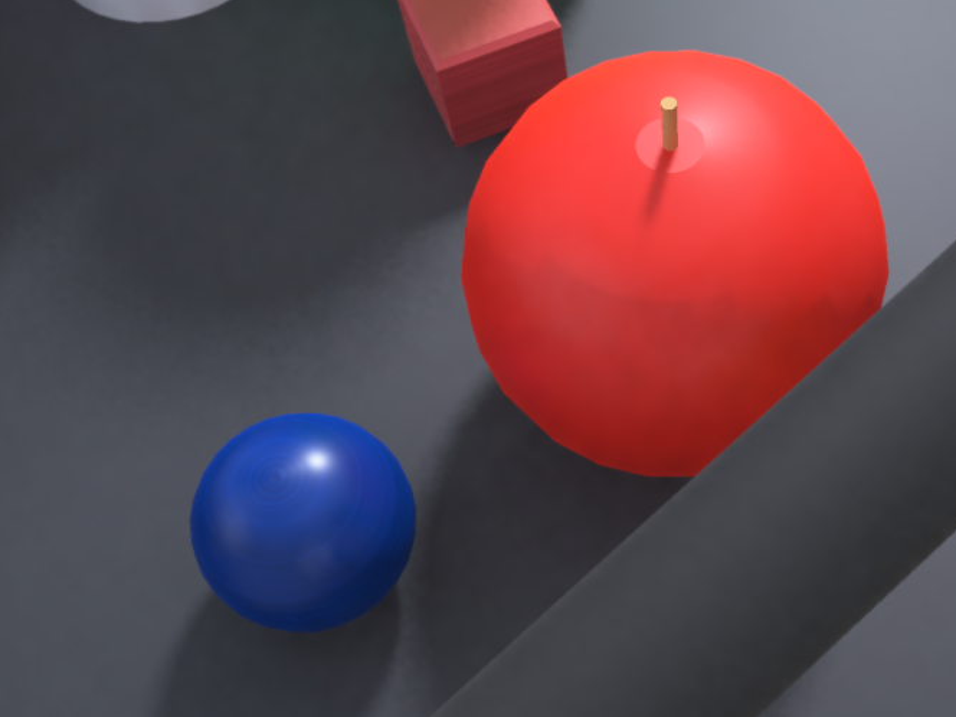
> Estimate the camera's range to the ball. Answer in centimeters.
Looks like 22.3 centimeters.
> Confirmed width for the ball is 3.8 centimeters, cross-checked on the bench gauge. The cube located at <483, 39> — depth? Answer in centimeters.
That's 28.2 centimeters.
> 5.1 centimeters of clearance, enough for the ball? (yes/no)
Yes
